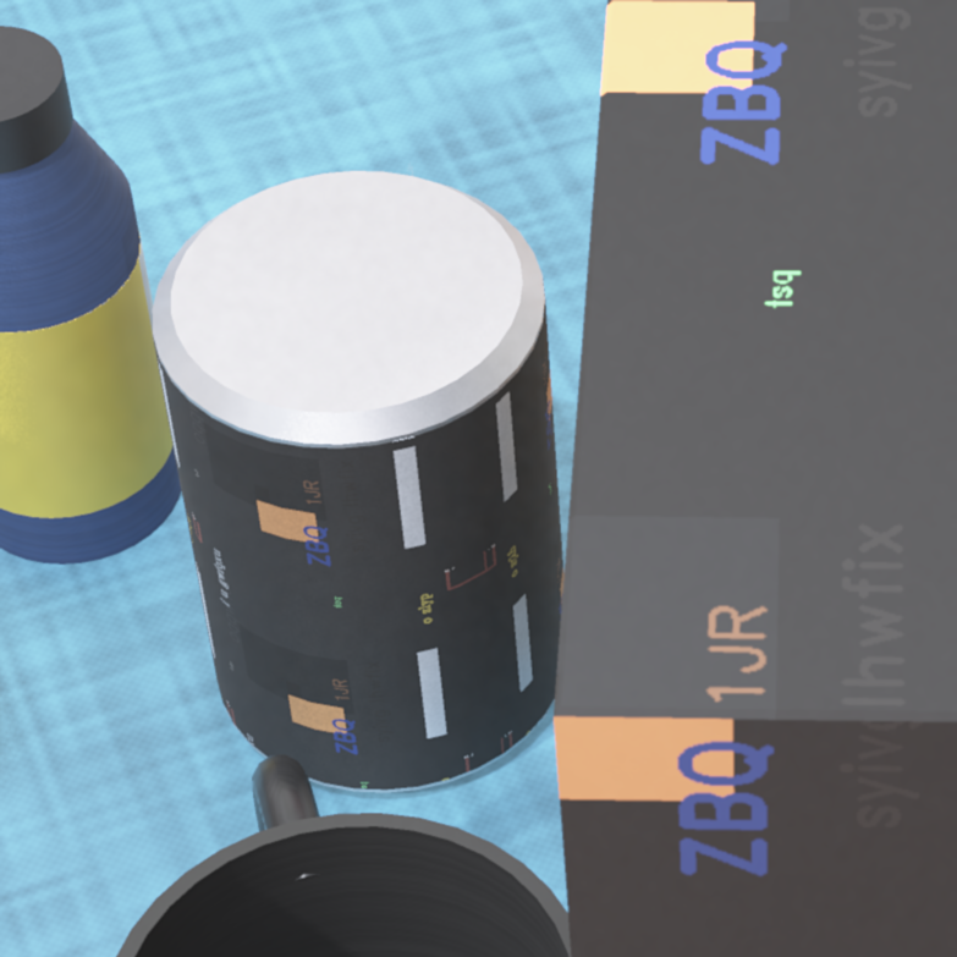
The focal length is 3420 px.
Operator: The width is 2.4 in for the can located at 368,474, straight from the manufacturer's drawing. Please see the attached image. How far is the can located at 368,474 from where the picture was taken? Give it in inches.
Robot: ~20.8 in
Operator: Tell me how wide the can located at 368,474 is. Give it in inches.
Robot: 2.4 in
